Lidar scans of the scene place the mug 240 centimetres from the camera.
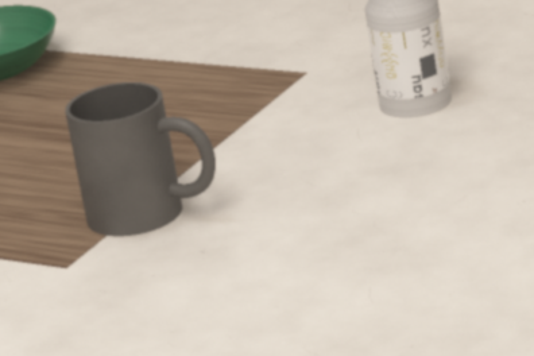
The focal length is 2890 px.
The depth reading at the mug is 240 centimetres.
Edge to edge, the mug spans 11 centimetres.
